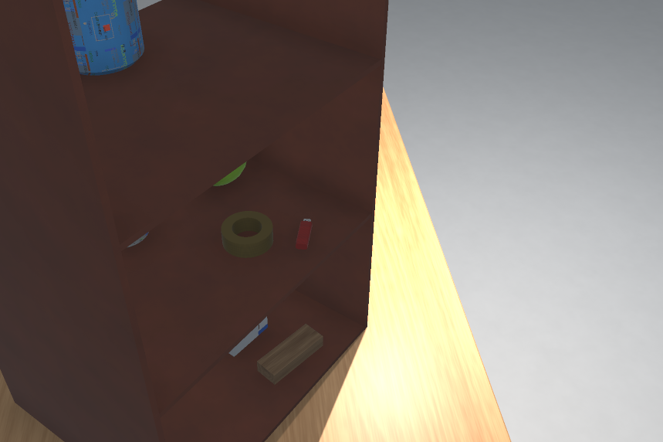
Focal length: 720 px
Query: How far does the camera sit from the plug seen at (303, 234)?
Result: 77.3 centimeters
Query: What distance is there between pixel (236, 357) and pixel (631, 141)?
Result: 197.3 centimeters
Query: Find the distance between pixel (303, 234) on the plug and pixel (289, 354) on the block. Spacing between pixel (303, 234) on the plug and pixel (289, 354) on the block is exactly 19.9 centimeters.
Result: 19.9 centimeters
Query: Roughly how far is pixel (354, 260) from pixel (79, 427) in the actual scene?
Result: 39.3 centimeters
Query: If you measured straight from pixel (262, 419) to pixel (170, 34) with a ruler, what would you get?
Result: 47.9 centimeters
